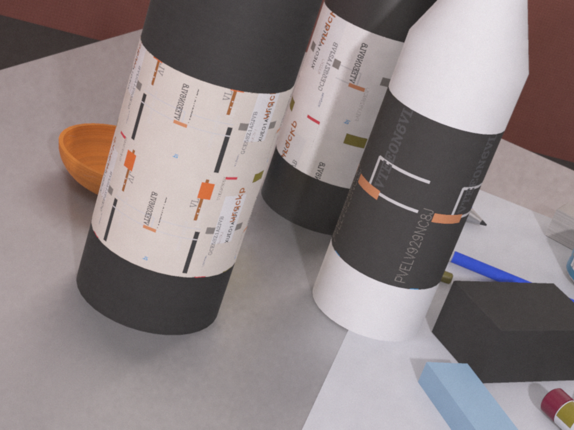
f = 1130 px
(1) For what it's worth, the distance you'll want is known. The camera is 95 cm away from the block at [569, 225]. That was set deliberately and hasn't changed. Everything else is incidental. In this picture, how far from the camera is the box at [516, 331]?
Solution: Roughly 69.7 cm.
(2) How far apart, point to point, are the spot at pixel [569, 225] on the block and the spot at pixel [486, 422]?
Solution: Roughly 35 cm.
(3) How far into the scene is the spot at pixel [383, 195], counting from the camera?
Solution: Roughly 68.3 cm.
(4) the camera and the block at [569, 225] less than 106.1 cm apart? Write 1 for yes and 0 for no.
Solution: 1
